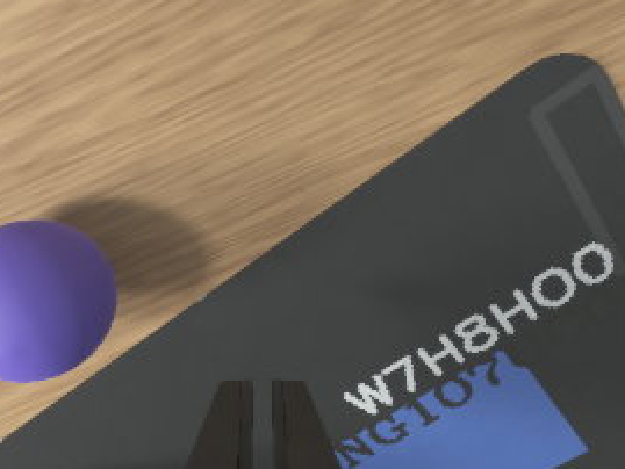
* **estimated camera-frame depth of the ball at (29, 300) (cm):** 11
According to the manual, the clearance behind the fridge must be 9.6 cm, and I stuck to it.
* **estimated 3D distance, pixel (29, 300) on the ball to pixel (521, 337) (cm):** 15
